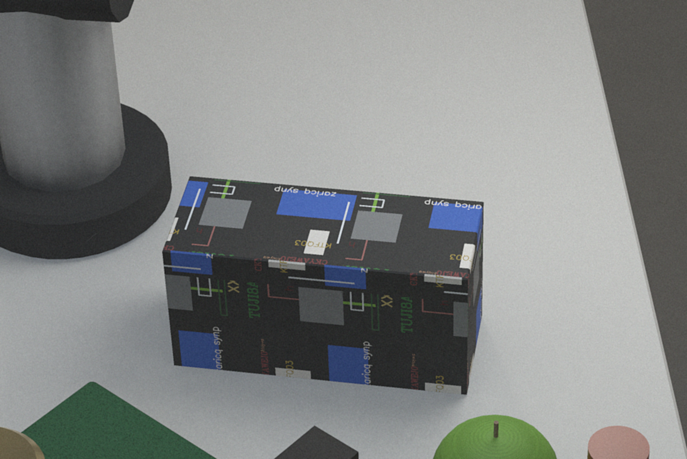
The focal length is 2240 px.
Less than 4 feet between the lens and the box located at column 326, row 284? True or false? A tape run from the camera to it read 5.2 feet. false
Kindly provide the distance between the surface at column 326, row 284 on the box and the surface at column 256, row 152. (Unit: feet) 1 foot
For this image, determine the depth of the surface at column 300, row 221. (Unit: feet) 5.3 feet
